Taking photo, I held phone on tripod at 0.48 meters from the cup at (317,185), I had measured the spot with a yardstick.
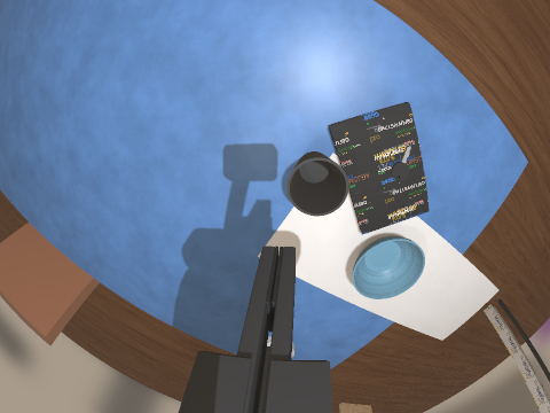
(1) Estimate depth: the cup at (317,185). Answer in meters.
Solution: 0.48 meters
